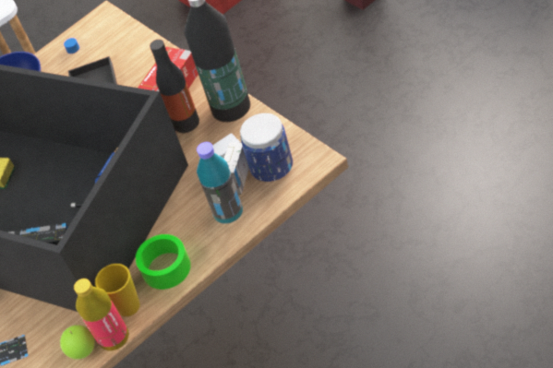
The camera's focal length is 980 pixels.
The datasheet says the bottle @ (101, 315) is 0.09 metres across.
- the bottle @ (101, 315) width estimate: 0.09 metres
